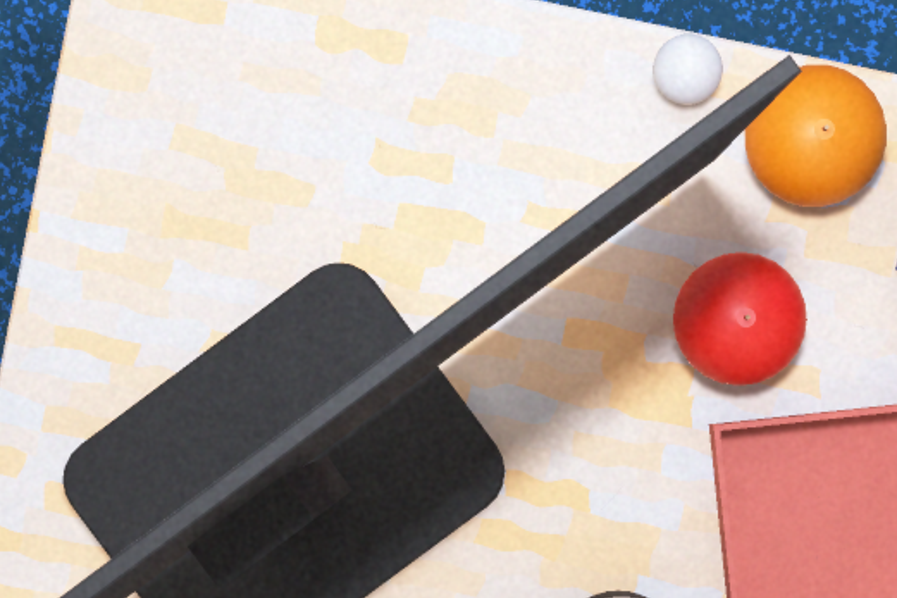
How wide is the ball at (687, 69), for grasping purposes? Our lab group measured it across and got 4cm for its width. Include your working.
True size ~ 4.0 cm (from the question)
No estimate is needed, so the answer is 4.0 cm.
